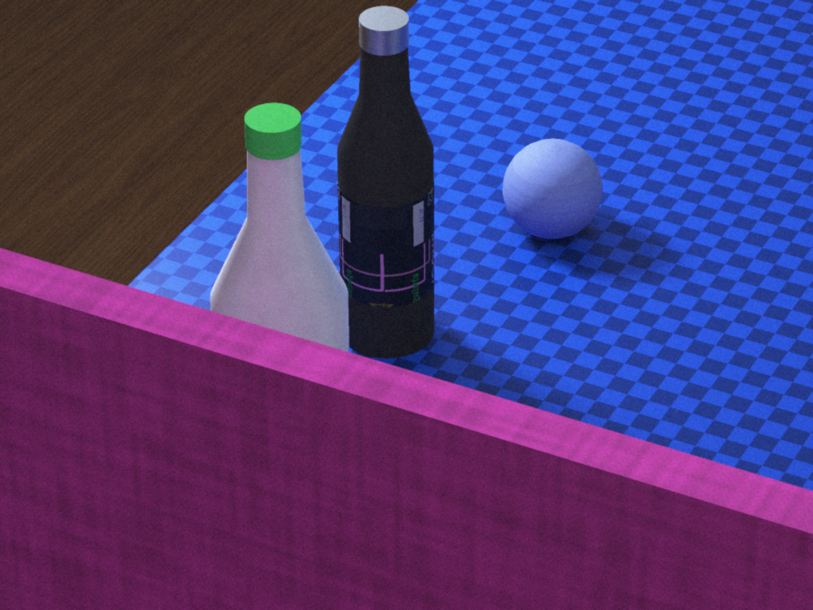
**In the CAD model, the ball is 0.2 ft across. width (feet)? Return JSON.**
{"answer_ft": 0.2}

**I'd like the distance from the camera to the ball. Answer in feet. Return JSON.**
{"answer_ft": 6.2}

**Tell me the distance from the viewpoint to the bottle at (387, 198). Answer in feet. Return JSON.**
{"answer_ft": 5.8}

